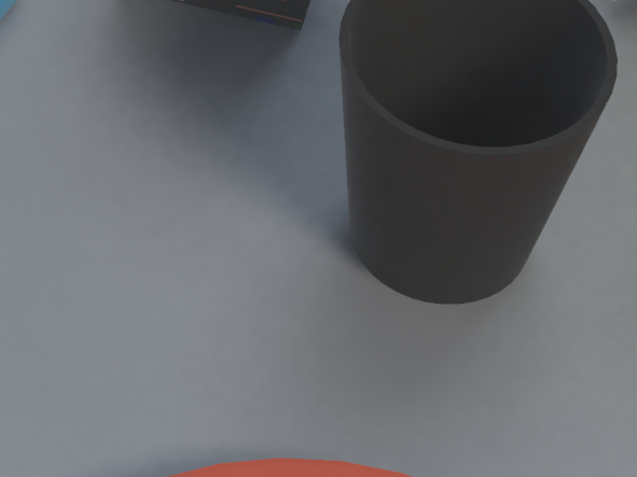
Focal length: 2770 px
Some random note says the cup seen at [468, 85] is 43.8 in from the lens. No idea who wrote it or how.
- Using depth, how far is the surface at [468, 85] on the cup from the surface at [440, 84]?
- 0.4 in.
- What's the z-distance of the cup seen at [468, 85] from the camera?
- 35.5 in.
